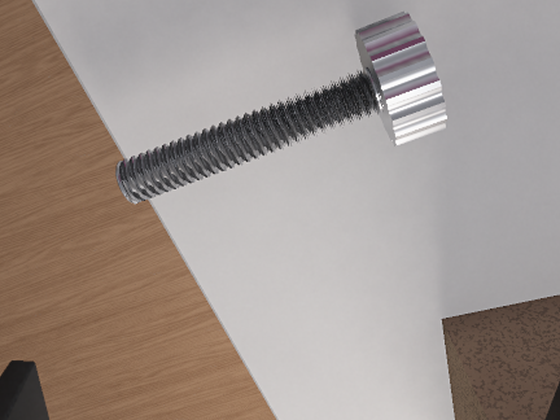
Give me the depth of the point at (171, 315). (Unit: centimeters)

114.8

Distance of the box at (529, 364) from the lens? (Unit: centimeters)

26.5

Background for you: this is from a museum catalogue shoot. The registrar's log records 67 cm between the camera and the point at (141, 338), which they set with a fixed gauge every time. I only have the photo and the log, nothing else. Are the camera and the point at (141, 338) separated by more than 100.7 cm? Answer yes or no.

No

